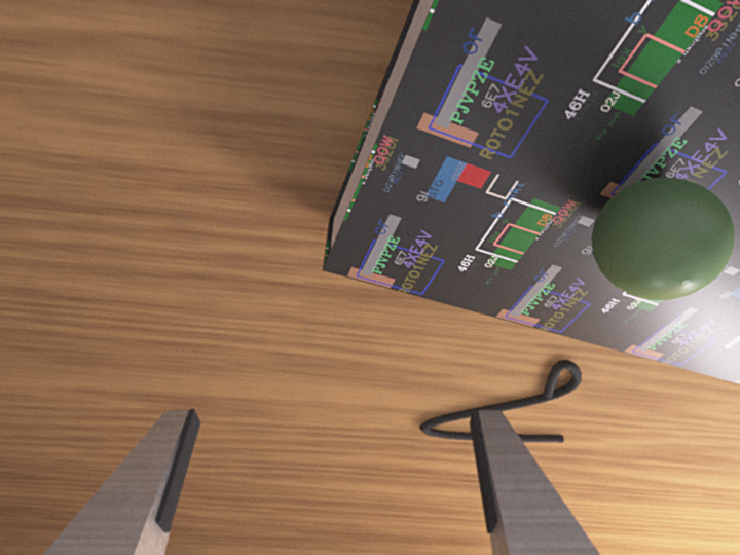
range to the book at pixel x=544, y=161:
160 millimeters
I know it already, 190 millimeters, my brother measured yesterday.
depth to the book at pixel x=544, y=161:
190 millimeters
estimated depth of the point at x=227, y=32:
197 millimeters
